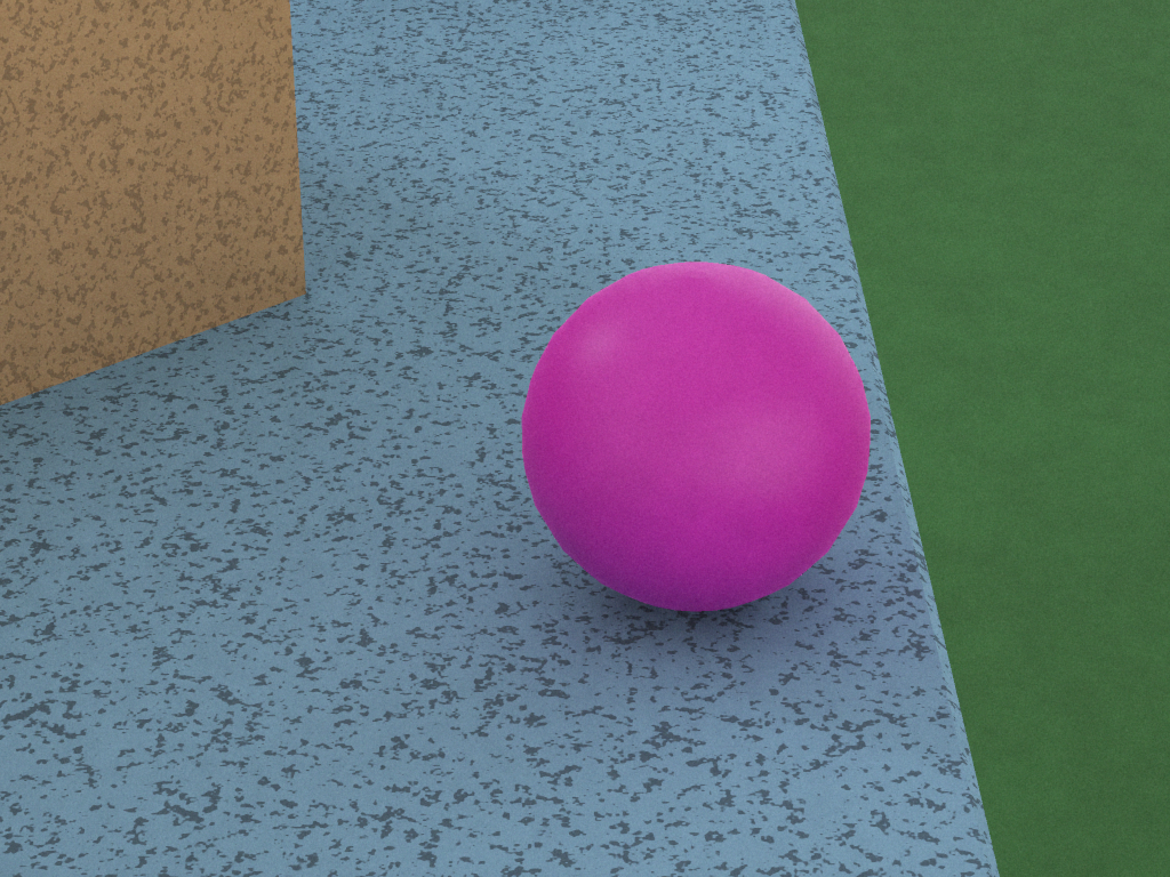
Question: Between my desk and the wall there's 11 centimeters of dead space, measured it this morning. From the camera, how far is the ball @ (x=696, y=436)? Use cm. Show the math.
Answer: Real size ~ 5.5 cm
Endpoints: (522, 436), (870, 436)
Apparent size = 870 - 522 = 348 px
Focal length ~ 2890 px
Depth = focal length * real size / apparent size = 2890 * 5.5 / 348 = 45.7 cm
